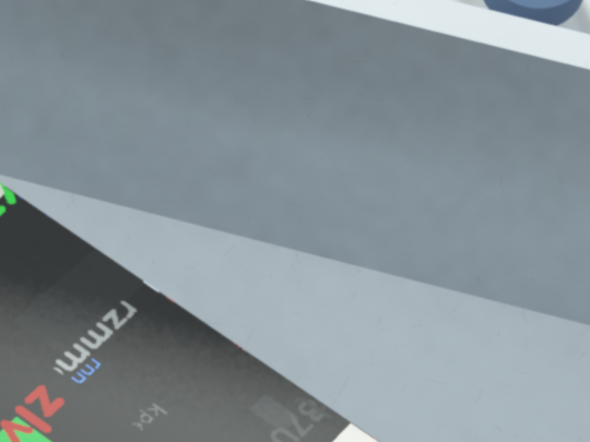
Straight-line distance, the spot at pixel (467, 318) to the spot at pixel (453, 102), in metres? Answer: The distance is about 0.13 meters.
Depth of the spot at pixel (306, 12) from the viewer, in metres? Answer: That's 0.786 meters.
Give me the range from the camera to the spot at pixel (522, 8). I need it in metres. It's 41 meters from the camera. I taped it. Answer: Roughly 0.808 meters. The 41 meters figure must have the wrong number or unit.
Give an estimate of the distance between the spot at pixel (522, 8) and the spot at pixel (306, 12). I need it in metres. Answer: ~0.063 meters
